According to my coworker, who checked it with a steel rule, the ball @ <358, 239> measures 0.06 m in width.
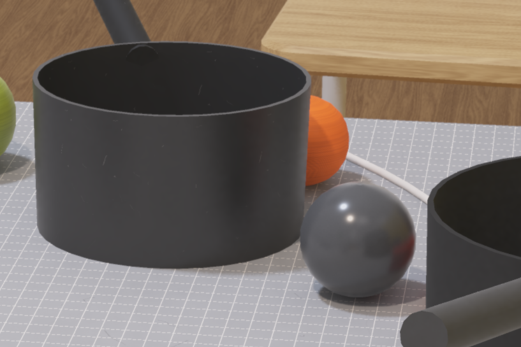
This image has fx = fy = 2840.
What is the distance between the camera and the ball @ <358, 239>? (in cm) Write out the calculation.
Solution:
Real size = 6.0 cm (from the question)
Edges: (300, 239), (416, 239)
Apparent size = 416 - 300 = 116 px
Depth = focal length * real size / apparent size = 2840 * 6.0 / 116 = 146.9 cm
